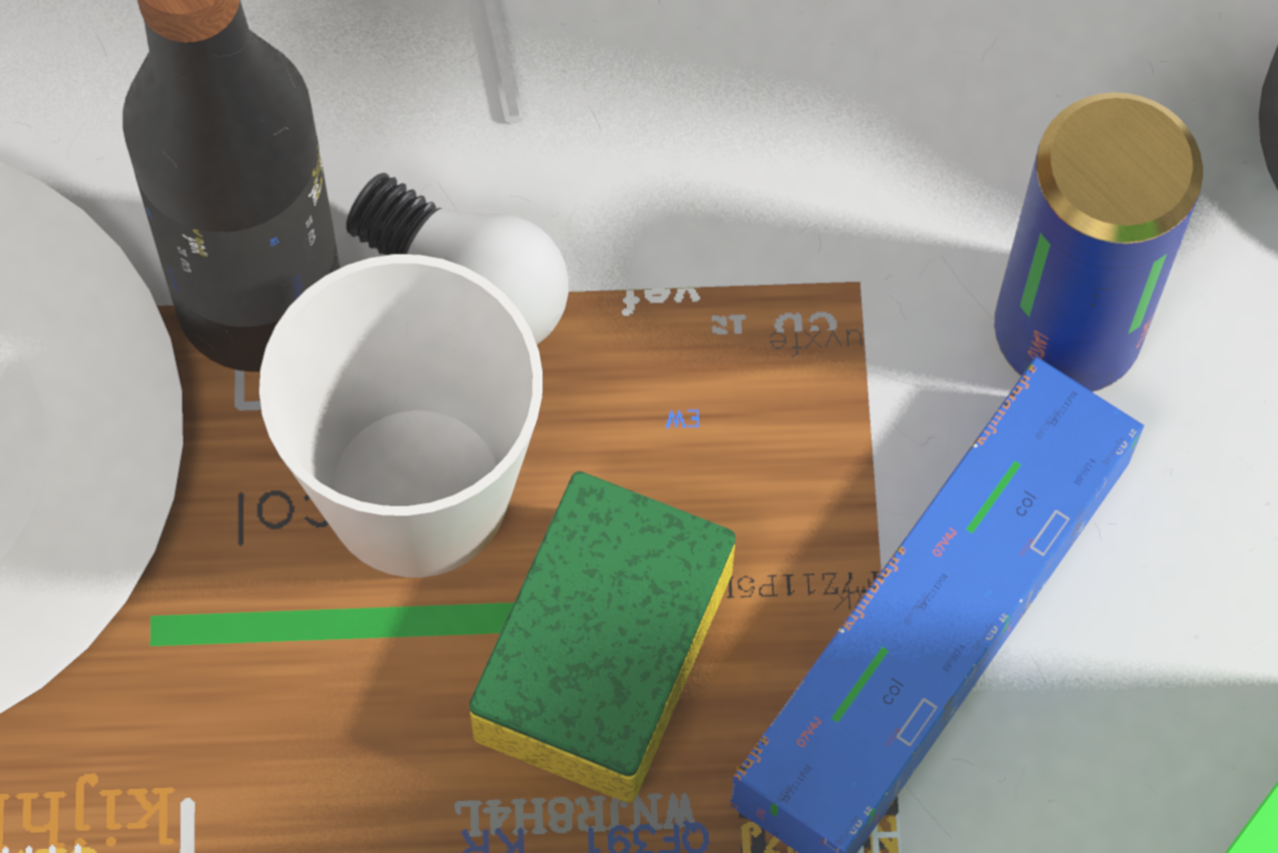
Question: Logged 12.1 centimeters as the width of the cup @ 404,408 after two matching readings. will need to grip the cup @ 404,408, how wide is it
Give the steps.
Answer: Real size = 12.1 cm (as stated)
No estimate is needed, so the answer is 12.1 cm.
